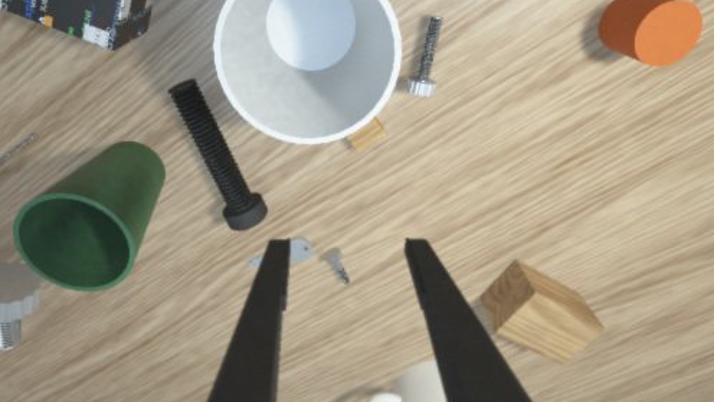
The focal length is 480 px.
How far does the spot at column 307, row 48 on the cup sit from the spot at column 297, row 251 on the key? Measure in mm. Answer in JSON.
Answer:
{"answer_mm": 158}
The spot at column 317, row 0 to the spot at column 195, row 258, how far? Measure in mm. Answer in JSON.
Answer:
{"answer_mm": 220}
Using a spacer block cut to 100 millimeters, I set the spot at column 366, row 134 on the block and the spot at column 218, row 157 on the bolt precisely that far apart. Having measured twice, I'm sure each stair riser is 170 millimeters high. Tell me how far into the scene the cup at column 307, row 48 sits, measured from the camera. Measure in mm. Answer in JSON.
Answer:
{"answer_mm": 300}
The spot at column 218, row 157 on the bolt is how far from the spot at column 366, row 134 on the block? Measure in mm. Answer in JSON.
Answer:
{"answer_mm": 100}
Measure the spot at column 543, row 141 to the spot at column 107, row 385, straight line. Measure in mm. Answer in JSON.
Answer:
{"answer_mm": 436}
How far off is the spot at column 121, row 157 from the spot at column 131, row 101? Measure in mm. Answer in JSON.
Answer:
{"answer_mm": 42}
